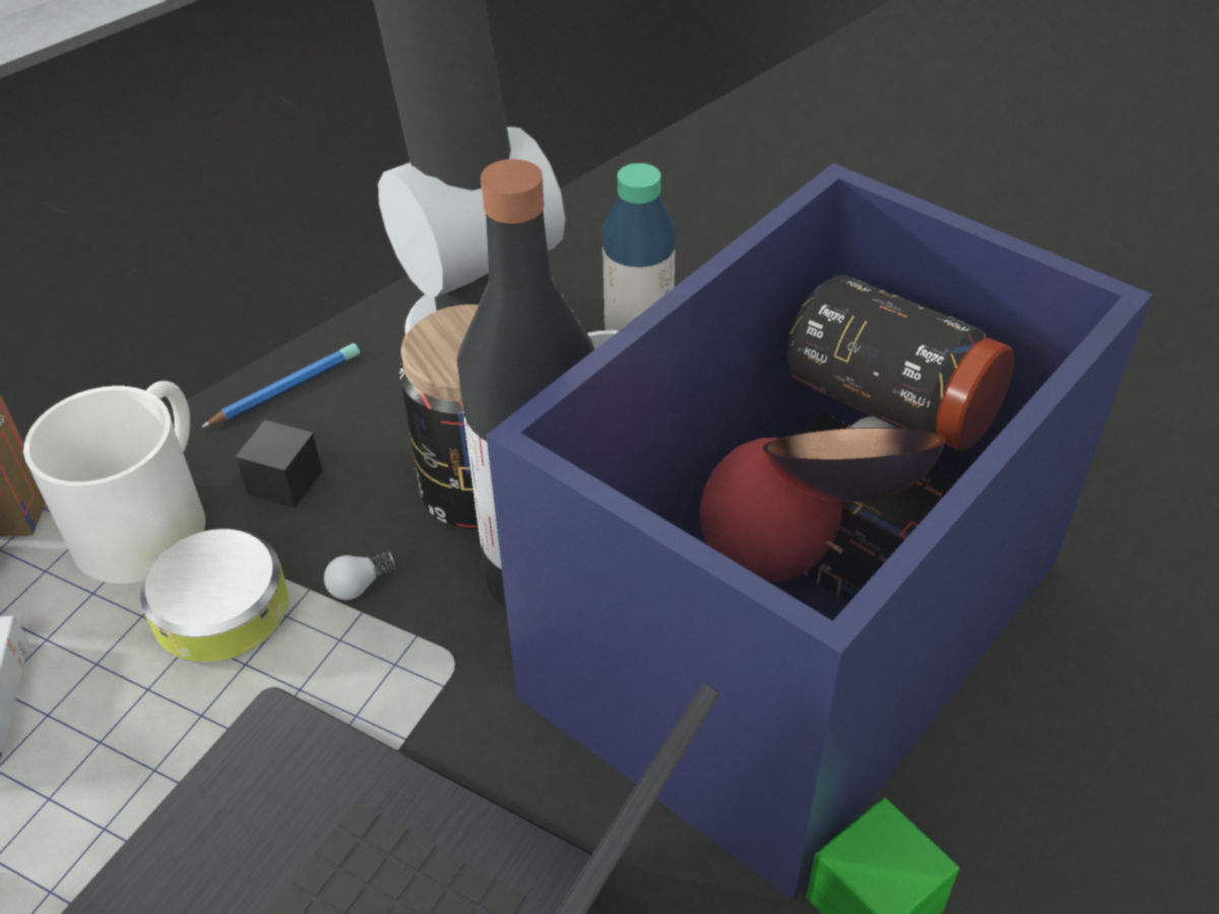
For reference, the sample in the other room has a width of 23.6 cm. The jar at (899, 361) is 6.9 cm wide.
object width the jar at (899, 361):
6.9 cm
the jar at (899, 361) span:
12.8 cm
